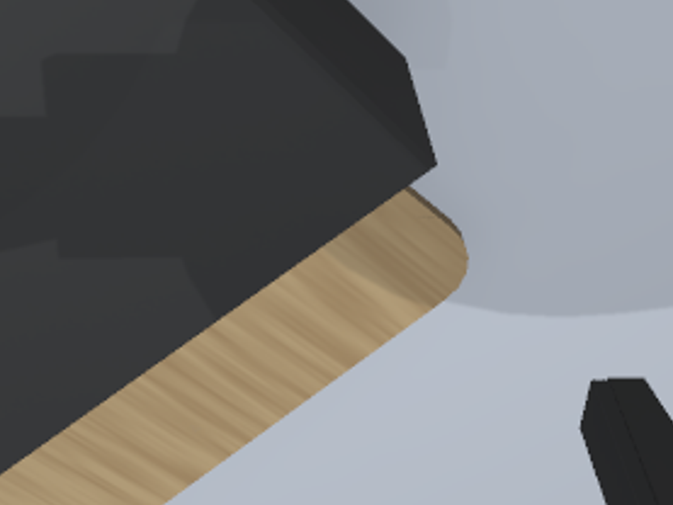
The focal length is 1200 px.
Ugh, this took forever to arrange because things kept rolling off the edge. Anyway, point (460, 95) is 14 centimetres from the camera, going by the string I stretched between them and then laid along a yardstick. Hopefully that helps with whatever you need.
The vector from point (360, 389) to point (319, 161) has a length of 6 centimetres.
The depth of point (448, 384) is 17 centimetres.
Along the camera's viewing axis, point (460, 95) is 14 centimetres out.
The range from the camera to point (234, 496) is 18 centimetres.
